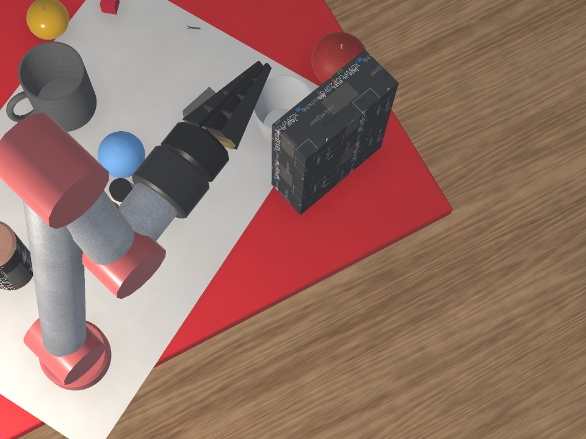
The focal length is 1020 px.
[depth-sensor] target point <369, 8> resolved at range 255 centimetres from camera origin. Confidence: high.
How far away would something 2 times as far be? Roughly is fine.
510 centimetres
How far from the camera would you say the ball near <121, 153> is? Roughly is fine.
146 centimetres
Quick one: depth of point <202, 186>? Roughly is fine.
111 centimetres
